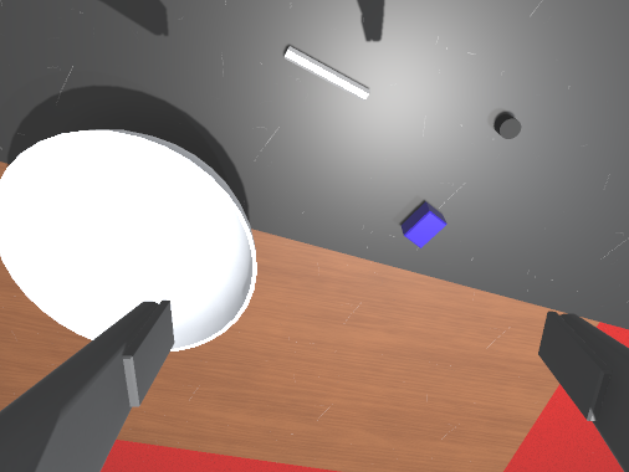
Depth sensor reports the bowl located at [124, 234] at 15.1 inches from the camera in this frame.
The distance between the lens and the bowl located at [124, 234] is 15.1 inches.
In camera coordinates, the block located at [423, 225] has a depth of 13.7 inches.
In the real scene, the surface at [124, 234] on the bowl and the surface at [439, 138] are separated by 11.2 inches, point to point.
